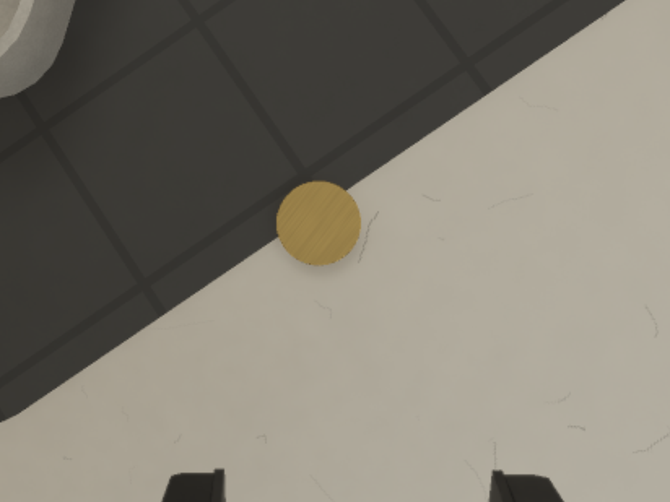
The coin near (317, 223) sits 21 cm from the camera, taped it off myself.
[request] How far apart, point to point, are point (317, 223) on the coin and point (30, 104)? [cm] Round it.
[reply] approximately 8 cm
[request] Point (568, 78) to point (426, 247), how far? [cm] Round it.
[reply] approximately 5 cm
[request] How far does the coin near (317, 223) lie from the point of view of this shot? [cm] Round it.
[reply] 21 cm
